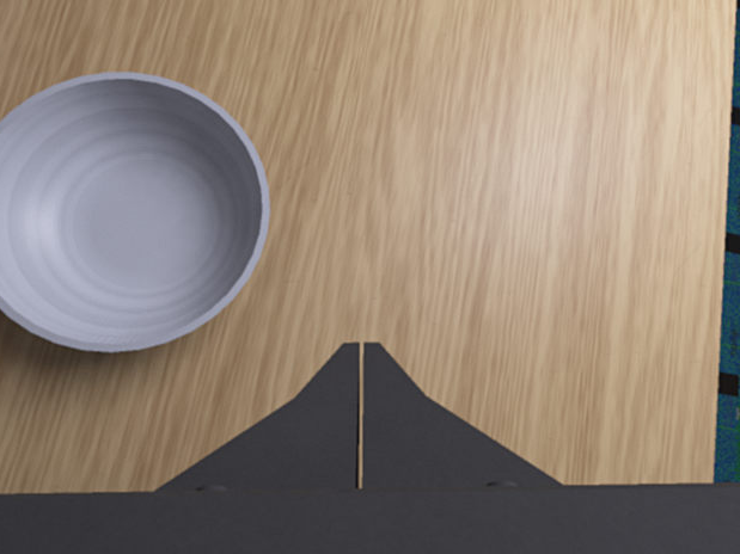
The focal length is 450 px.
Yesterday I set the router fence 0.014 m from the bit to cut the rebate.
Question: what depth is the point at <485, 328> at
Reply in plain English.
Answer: The point at <485, 328> sits about 0.221 m away.

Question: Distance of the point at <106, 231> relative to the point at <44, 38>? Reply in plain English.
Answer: 0.1 m or so.

